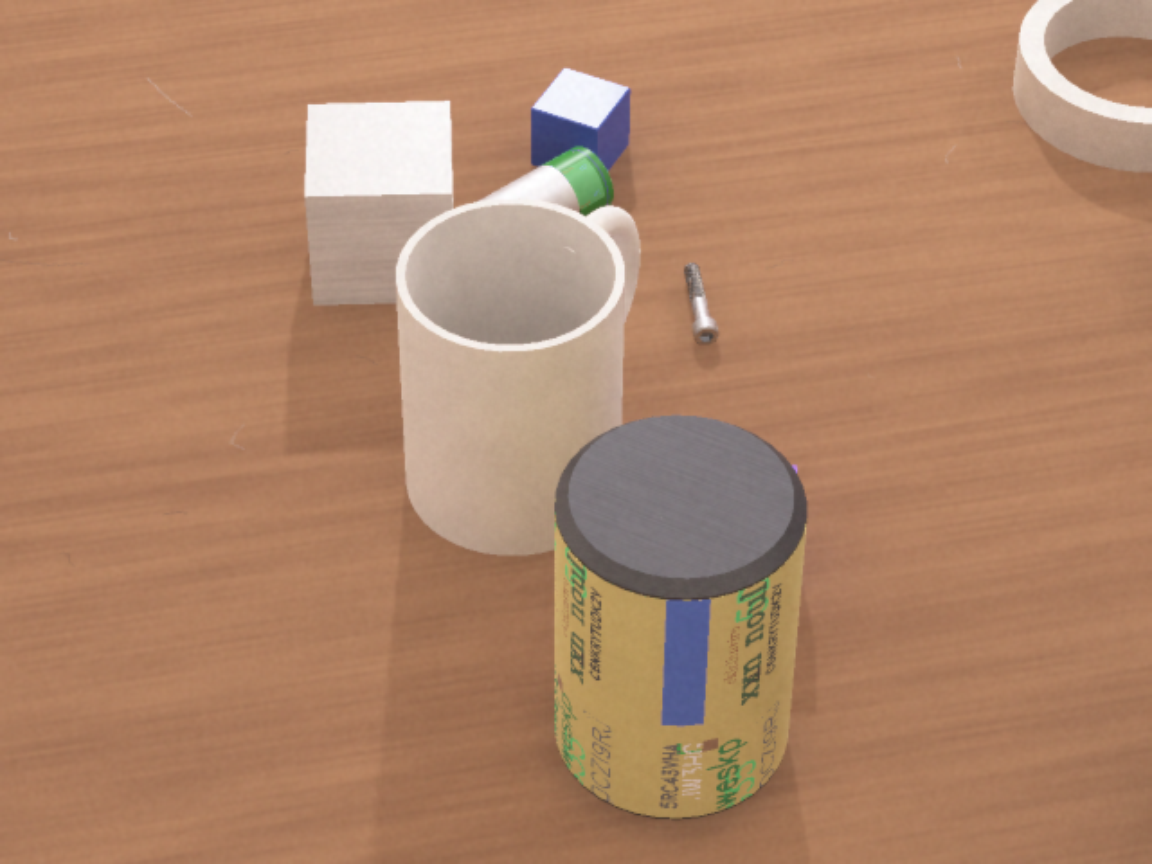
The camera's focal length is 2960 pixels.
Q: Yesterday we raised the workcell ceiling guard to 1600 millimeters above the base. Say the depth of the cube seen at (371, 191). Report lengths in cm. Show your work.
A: True size: about 7.3 cm
Edge pixels: (376, 102), (381, 302)
Size in the image = sqrt((381 - 376)^2 + (302 - 102)^2) = 200 px
Depth = focal length * true size / size in the image = 2960 * 7.3 / 200 = 108.0 cm
